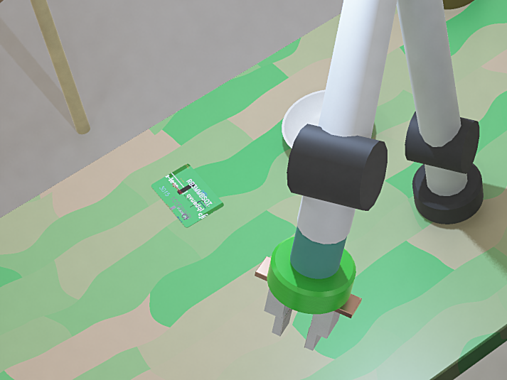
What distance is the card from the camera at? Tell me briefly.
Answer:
The depth of the card is 2 meters.
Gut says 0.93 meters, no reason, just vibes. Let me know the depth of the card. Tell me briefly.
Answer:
The scene depth at the card is 2 meters.
